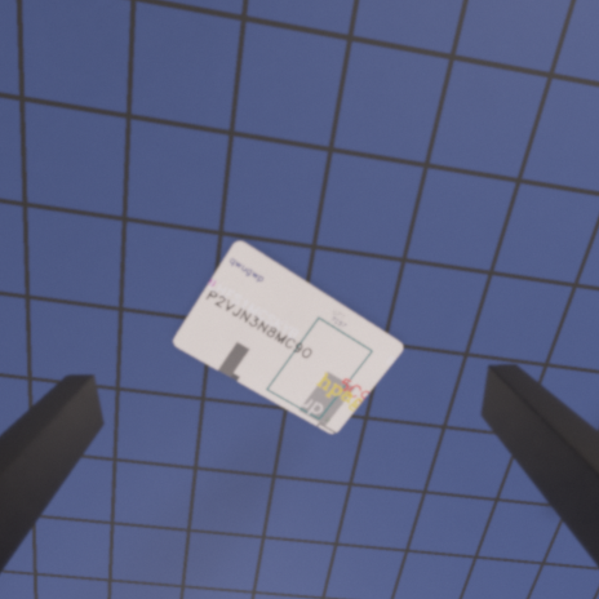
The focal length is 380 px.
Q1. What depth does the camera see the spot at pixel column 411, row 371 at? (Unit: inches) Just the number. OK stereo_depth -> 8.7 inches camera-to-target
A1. 8.7

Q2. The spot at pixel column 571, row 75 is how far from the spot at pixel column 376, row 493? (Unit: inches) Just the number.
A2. 9.7

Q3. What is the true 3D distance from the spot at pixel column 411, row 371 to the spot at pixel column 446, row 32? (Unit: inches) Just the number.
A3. 6.6

